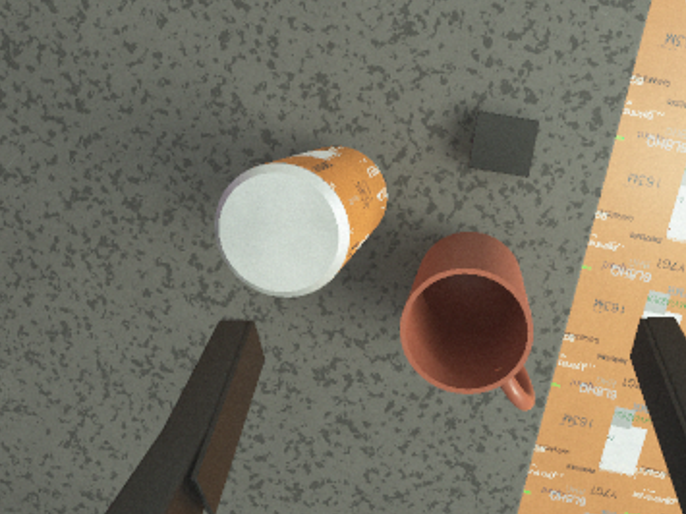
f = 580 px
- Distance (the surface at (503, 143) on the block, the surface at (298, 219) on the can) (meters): 0.147
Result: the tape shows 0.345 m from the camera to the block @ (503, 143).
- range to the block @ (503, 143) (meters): 0.345
